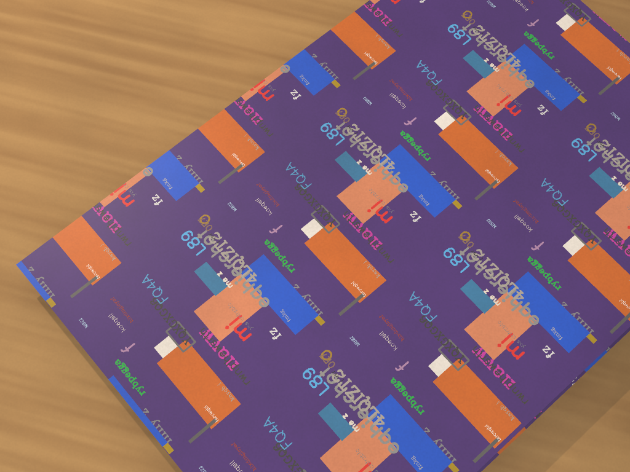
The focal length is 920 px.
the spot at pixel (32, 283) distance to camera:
336 mm
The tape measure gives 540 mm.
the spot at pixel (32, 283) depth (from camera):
540 mm
